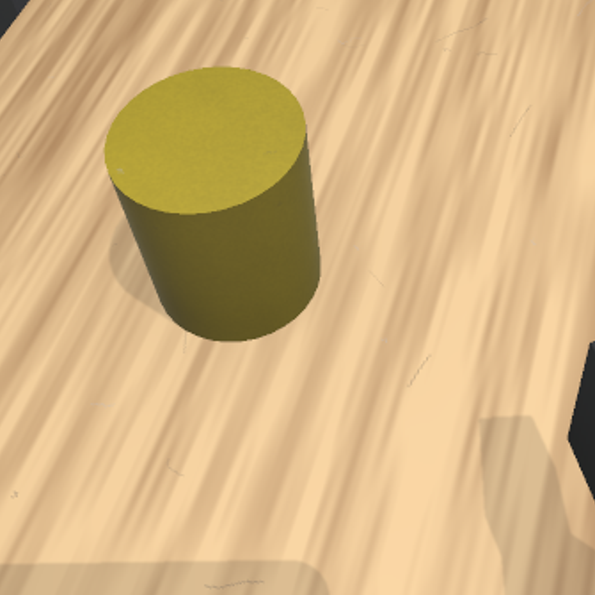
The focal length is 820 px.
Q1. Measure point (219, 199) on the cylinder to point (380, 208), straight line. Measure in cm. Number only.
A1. 5.7

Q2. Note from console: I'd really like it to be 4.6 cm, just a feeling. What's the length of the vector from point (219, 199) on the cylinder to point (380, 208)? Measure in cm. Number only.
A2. 5.7

